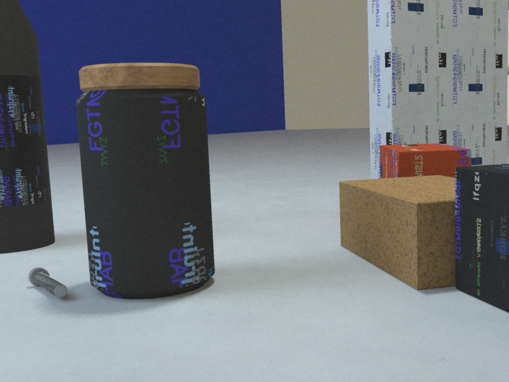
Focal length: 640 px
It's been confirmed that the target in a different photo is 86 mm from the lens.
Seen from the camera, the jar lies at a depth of 376 mm.
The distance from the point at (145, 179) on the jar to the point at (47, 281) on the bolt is 100 mm.
